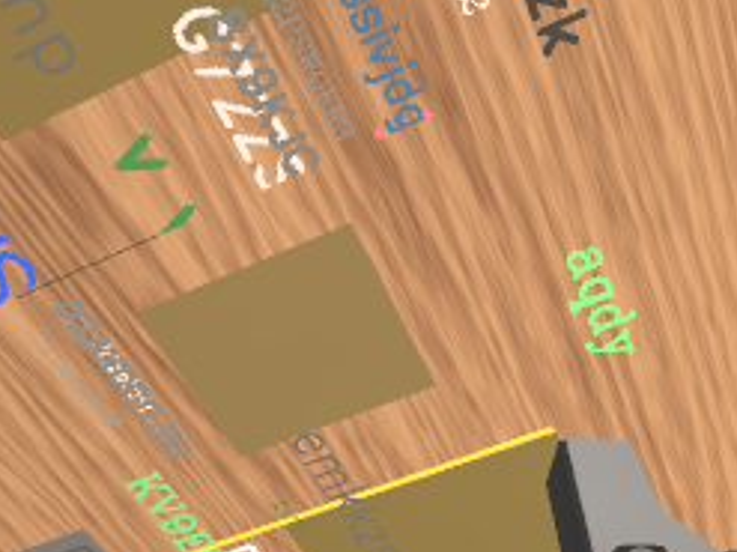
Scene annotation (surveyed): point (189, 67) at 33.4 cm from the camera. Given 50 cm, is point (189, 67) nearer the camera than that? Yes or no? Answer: yes
